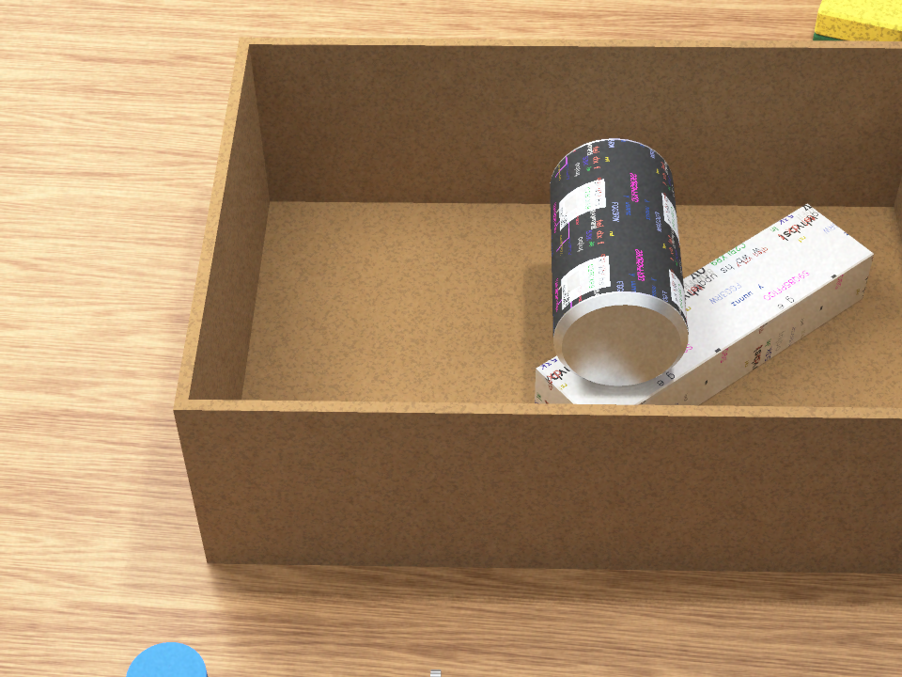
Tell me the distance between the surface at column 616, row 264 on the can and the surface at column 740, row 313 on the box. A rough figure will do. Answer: about 0.1 m
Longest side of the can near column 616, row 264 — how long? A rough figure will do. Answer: about 0.13 m
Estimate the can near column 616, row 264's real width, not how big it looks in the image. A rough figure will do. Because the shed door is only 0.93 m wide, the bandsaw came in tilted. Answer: about 0.06 m
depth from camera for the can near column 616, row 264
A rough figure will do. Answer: about 0.79 m
